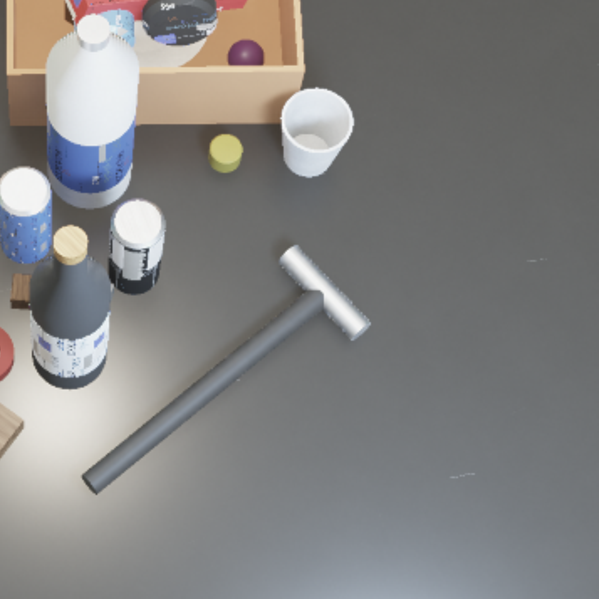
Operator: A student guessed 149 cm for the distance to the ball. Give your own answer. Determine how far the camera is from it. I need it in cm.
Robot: 206 cm
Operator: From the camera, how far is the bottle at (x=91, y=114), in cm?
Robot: 183 cm
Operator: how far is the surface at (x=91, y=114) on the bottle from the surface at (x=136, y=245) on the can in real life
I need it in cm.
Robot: 14 cm
